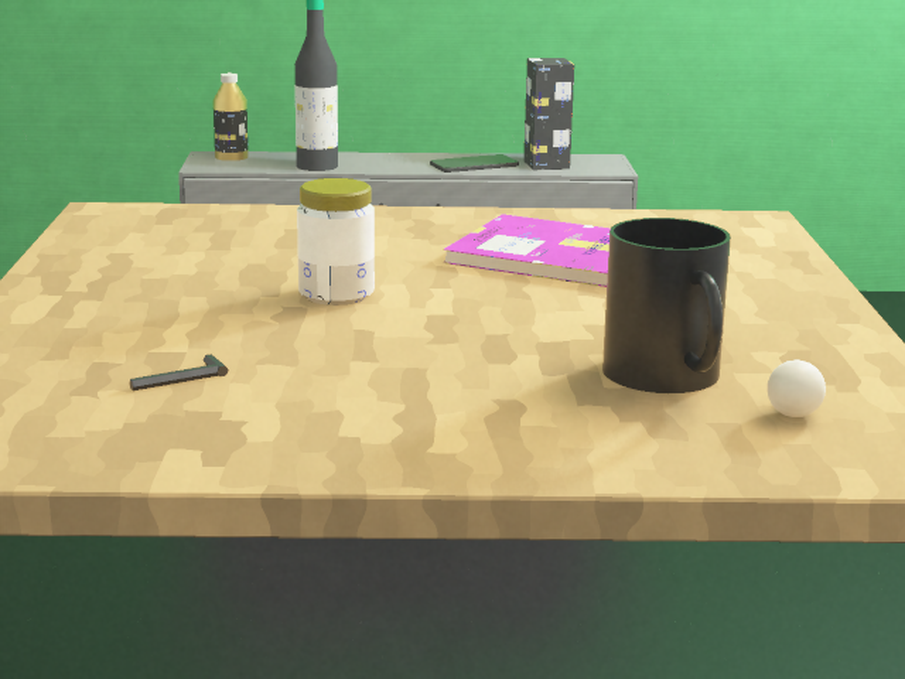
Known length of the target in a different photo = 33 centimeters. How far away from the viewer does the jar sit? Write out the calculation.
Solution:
Actual size: about 10.6 cm
Edge pixels: (335, 178), (335, 304)
Apparent size = 304 - 178 = 126 px
Focal length: about 1510 px
Depth = focal length * actual size / apparent size = 1510 * 10.6 / 126 = 127.0 cm
